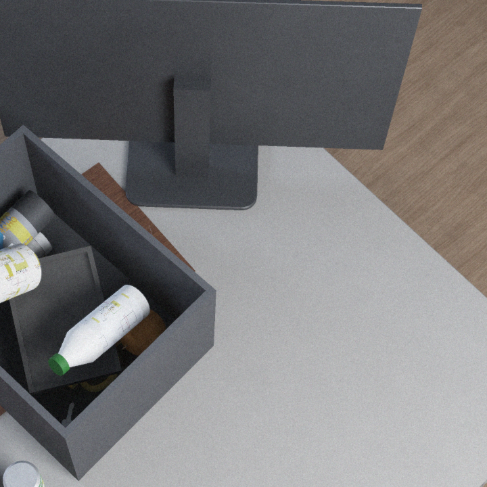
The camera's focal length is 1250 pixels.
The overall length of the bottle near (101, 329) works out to 0.18 m.
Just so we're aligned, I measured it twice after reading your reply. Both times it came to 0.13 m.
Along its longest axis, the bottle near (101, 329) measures 0.13 m.
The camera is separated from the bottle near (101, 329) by 1.32 m.
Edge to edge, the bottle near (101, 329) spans 0.04 m.
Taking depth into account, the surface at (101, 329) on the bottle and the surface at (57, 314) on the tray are 0.1 m apart.
